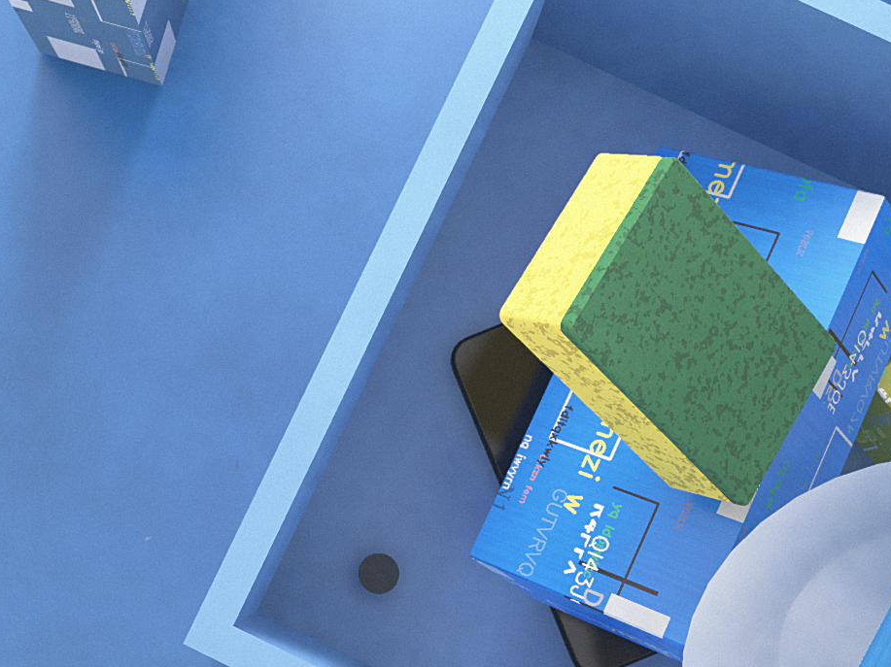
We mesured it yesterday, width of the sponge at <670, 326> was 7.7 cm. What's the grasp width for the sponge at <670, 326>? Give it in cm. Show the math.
Physical size = 7.7 cm (from the question)
No estimate is needed, so the answer is 7.7 cm.
